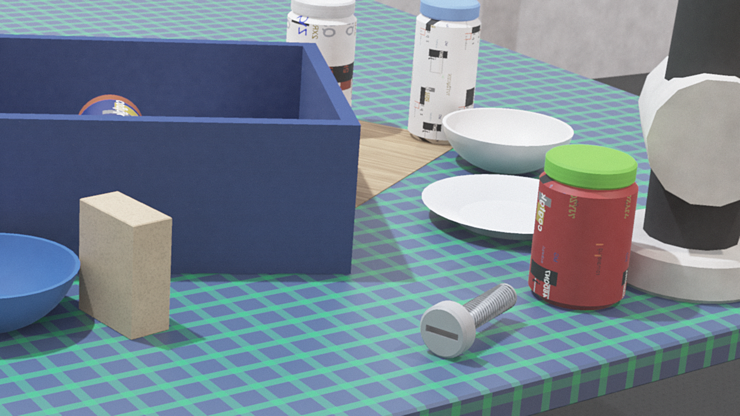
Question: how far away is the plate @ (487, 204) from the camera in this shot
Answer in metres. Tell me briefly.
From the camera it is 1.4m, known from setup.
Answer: Based on your figure, 1.4m.

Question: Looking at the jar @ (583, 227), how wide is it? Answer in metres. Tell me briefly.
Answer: 0.073m wide.

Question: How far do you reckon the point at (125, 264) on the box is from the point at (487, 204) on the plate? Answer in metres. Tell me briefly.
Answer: 0.423m

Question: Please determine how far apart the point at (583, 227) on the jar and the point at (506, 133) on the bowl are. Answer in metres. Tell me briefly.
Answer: 0.41m

